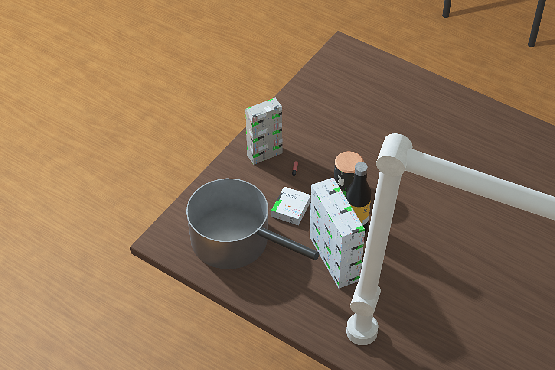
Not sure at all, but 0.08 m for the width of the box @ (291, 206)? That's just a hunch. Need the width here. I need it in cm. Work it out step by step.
Depth ≈ 265.9 cm
Endpoints: (276, 201), (305, 210)
Size in pixels = √((305 - 276)² + (210 - 201)²) = 30 px
Focal length ≈ 1040 px
Physical size = depth × size in pixels / focal length = 265.9 × 30 / 1040 = 7.7 cm
